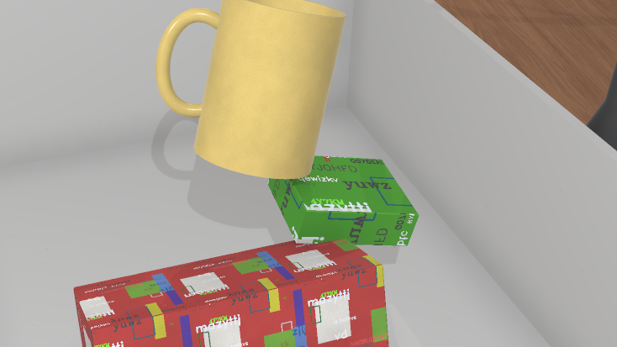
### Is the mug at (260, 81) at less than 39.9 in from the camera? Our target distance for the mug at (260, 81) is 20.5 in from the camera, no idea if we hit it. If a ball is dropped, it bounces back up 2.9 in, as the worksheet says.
Yes.

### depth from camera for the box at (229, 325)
~24.1 in.

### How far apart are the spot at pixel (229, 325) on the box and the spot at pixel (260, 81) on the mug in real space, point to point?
~6.2 in.

